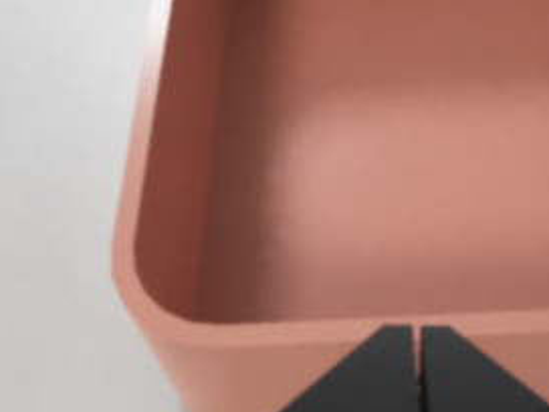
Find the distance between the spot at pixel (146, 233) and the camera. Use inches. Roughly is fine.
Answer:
13in.
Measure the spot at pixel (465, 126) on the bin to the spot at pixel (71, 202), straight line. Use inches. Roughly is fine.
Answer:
7in.
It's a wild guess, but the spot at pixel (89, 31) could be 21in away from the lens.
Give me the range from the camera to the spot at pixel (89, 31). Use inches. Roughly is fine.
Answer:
19in.
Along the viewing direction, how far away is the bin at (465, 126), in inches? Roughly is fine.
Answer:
16in.
